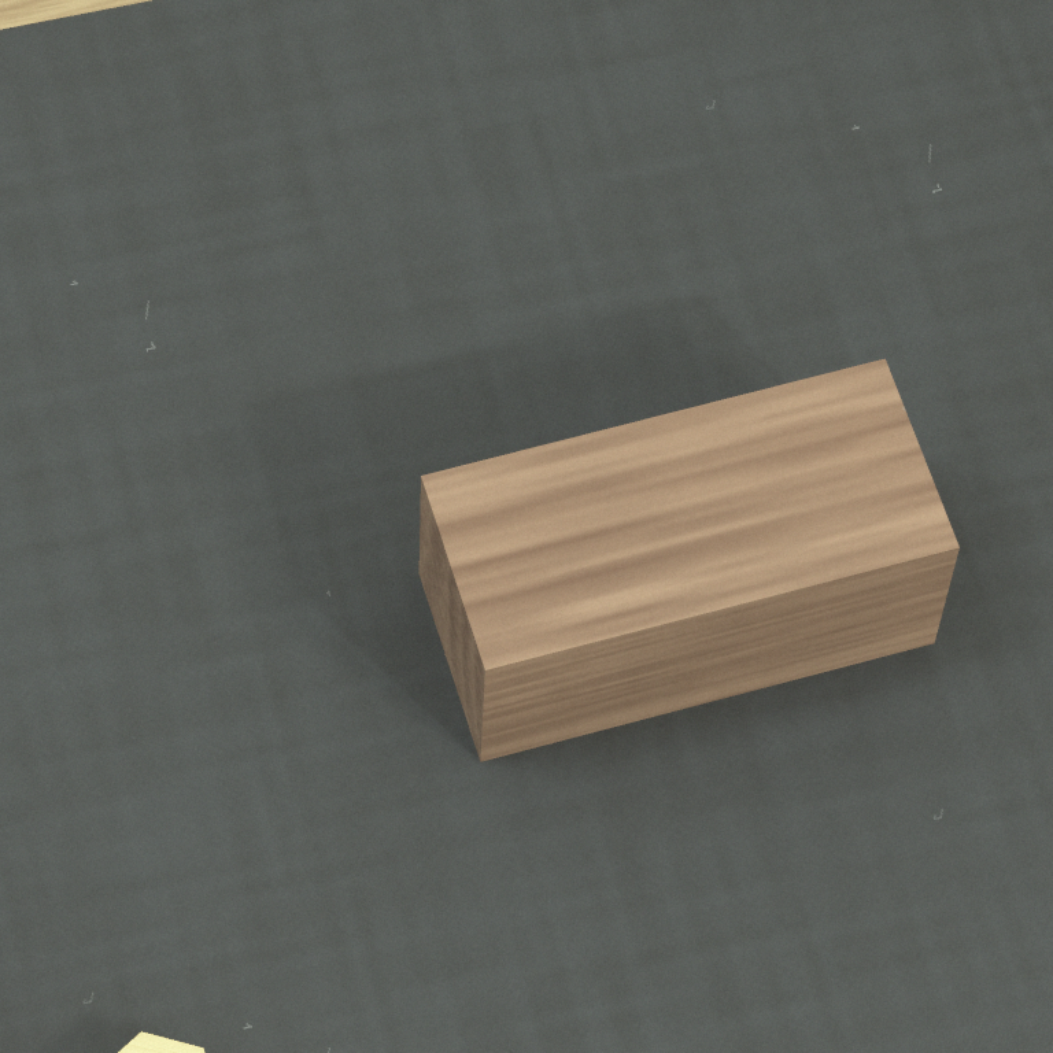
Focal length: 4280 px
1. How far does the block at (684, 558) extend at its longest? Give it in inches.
3.6 in
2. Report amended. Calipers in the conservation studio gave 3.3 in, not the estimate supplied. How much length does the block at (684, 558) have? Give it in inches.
3.3 in
